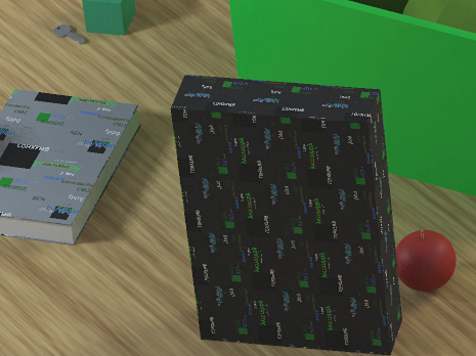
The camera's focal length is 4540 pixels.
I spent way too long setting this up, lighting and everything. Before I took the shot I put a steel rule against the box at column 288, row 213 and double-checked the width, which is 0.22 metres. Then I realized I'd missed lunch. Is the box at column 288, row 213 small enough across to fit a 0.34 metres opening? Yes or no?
yes

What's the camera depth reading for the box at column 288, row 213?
The camera is 4.73 metres from the box at column 288, row 213.

